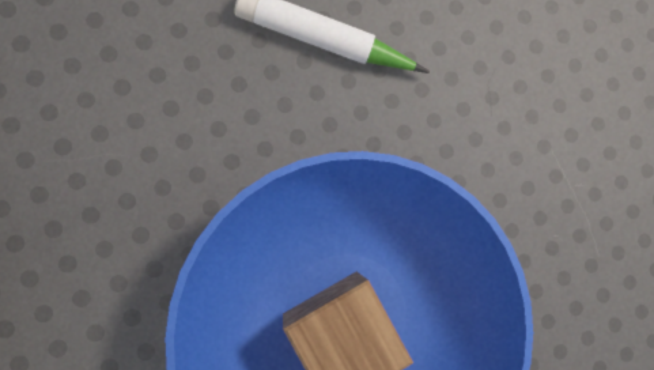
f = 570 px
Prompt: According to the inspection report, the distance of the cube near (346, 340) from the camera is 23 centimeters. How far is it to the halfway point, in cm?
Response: 11.5 centimeters

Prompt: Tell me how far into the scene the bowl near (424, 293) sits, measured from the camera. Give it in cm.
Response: 27.2 centimeters

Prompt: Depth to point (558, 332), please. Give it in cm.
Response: 28.2 centimeters

